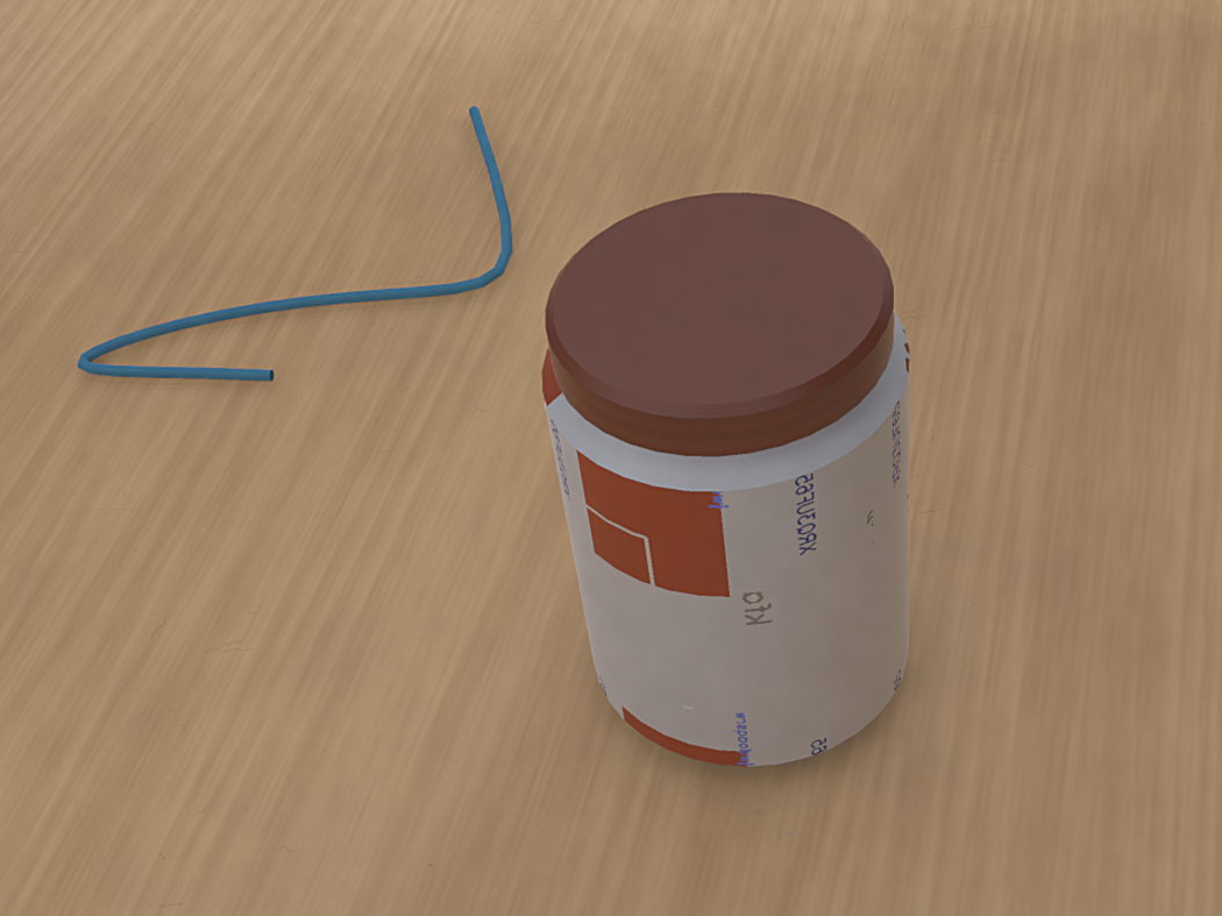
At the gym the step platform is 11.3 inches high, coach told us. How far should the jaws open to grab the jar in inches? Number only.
3.1
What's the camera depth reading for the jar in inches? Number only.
14.7
